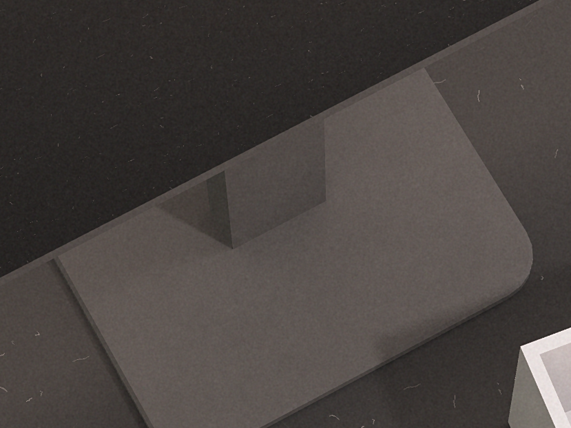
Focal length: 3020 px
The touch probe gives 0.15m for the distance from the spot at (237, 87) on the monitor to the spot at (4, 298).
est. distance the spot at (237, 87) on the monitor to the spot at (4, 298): 0.15m
